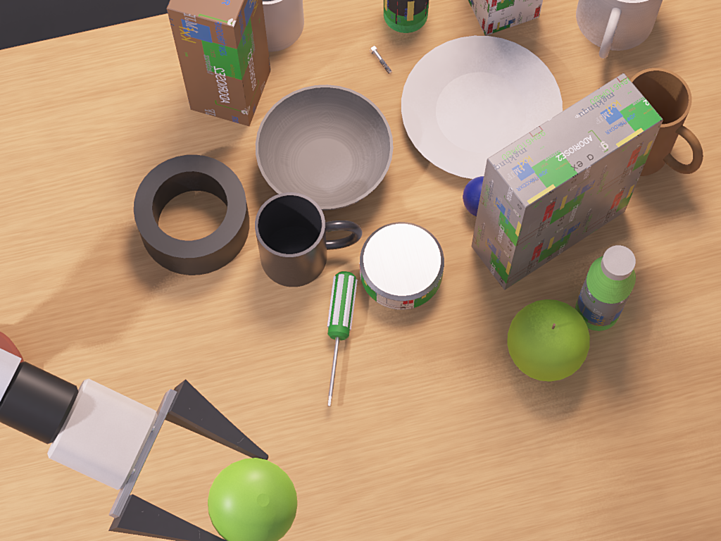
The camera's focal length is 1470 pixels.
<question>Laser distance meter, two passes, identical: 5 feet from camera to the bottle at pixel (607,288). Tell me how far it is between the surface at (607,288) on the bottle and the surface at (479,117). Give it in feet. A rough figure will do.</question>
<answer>approx. 1 foot</answer>
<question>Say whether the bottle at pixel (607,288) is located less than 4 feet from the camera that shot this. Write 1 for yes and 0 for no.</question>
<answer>0</answer>
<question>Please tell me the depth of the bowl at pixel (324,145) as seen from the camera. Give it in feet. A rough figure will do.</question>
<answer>approx. 6 feet</answer>
